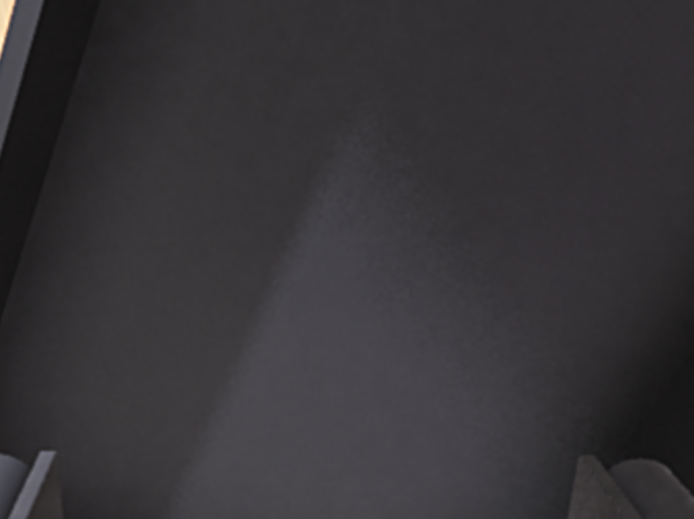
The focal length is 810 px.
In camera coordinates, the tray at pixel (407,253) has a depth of 21.2 centimetres.
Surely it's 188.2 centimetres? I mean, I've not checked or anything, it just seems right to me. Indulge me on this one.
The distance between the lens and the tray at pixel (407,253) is 21.2 centimetres.
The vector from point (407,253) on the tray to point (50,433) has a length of 11.7 centimetres.
